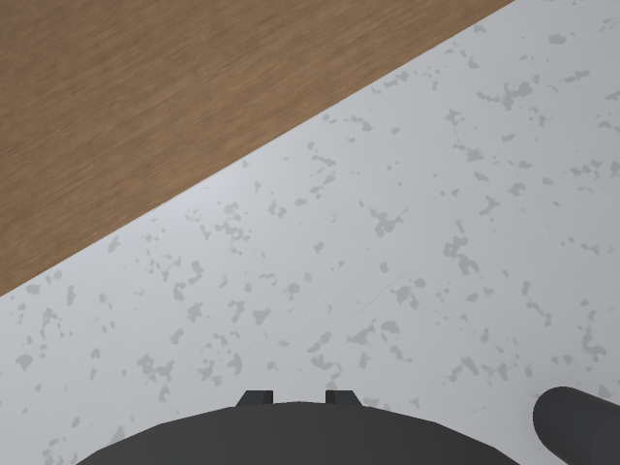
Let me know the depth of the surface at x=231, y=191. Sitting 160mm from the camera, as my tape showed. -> 160mm
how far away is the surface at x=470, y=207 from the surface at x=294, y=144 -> 87mm
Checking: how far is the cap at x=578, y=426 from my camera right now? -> 102mm
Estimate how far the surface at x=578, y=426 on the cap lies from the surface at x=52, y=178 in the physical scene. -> 1566mm
